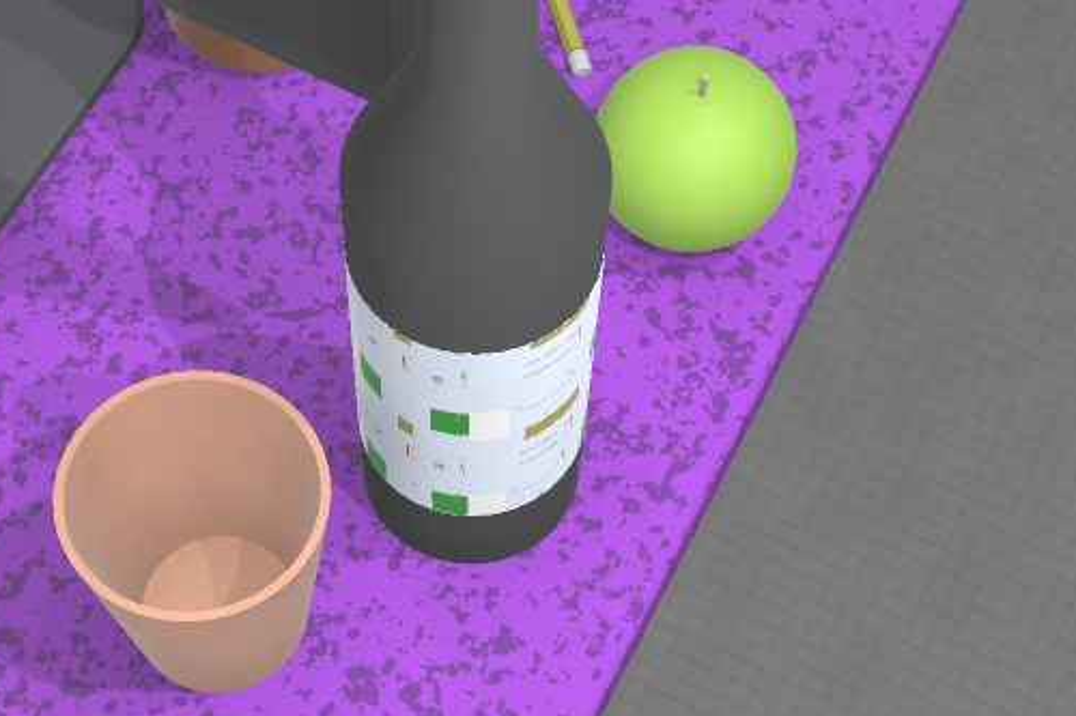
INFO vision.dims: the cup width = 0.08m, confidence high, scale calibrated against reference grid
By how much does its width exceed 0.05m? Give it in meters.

0.03m.

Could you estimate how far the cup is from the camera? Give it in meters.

0.76m.

